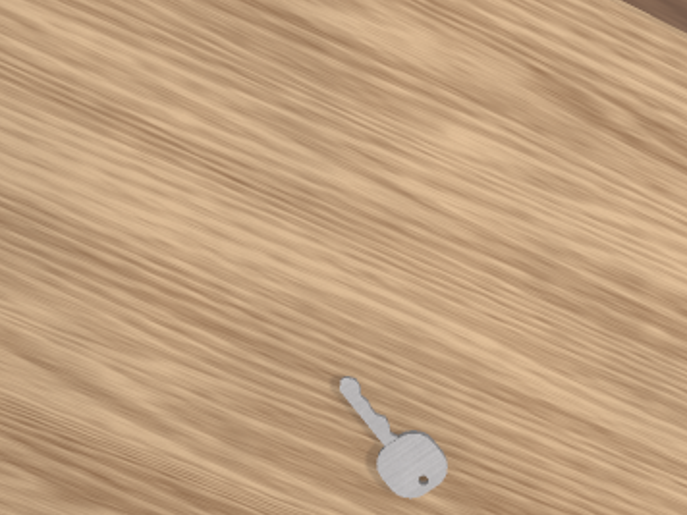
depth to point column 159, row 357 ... 31 centimetres
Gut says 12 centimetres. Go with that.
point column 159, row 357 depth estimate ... 31 centimetres
